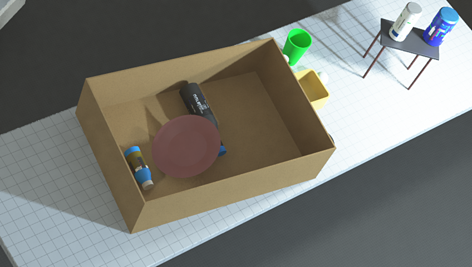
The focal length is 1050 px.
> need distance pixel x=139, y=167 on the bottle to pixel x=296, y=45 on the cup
2.3 feet
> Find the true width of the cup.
0.2 feet
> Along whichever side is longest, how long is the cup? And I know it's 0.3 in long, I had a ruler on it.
It looks closer to 0.3 feet, so I'd double-check that 0.3 in.
